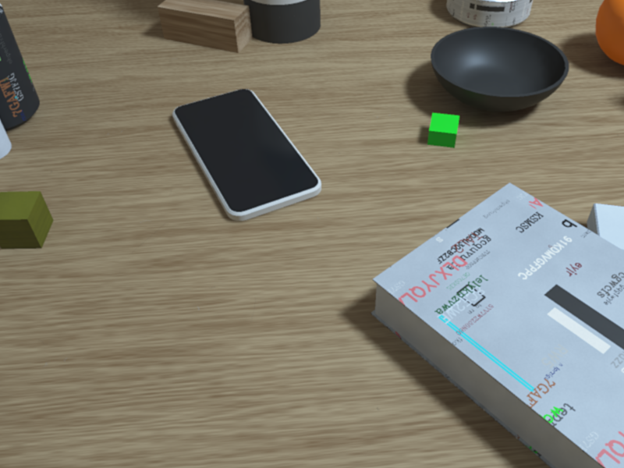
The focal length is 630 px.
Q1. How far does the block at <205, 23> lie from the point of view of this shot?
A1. 60.6 centimetres

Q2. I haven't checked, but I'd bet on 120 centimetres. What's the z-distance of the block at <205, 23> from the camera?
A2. 60.6 centimetres

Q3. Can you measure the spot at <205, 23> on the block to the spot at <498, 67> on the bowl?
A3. 27.7 centimetres

